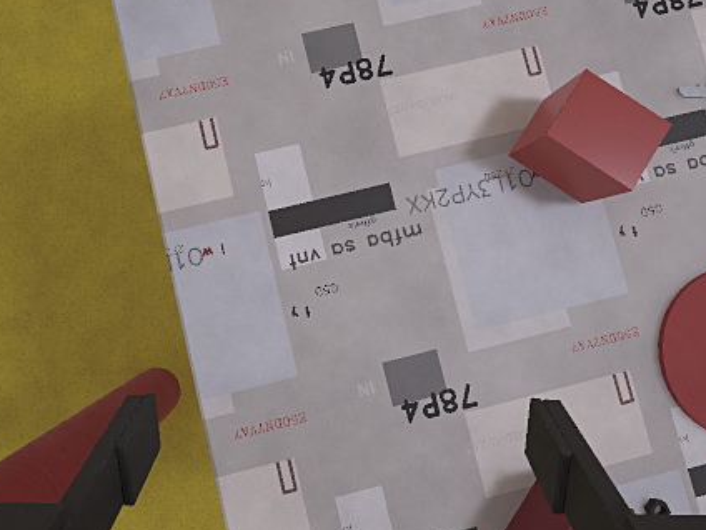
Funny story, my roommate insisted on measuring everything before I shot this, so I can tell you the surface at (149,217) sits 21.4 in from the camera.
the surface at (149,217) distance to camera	21.4 in
